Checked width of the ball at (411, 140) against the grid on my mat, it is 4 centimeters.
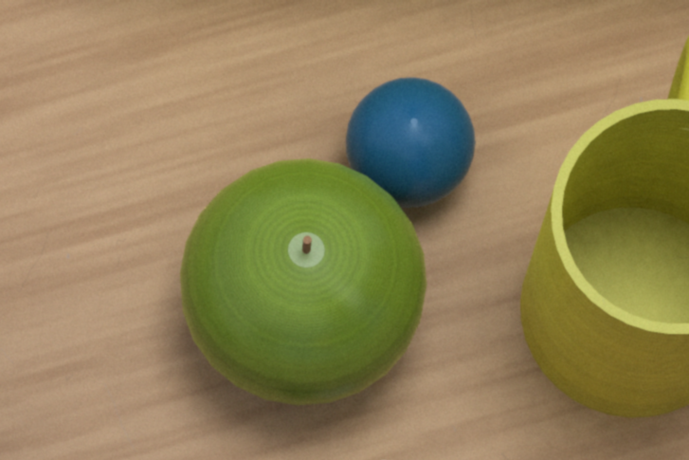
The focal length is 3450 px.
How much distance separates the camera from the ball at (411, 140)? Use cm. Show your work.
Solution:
Actual span ≈ 4.0 cm, as given
Endpoints: (362, 99), (463, 178)
Span in pixels = √((463 - 362)² + (178 - 99)²) = 128 px
Depth = focal length × actual span / span in pixels = 3450 × 4.0 / 128 = 107.8 cm
